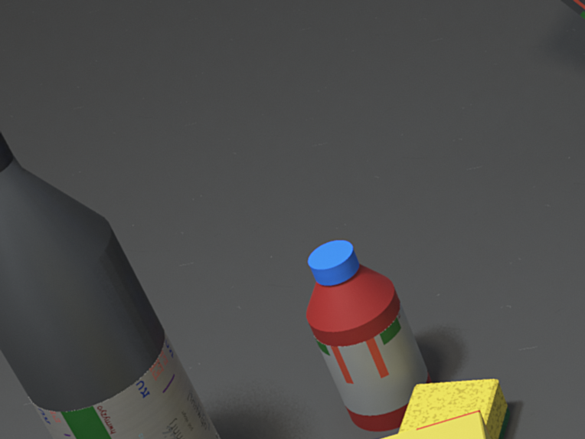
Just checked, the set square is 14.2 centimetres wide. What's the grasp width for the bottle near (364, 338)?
6 centimetres
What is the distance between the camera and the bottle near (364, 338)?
96.2 centimetres
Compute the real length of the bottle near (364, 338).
13.1 centimetres
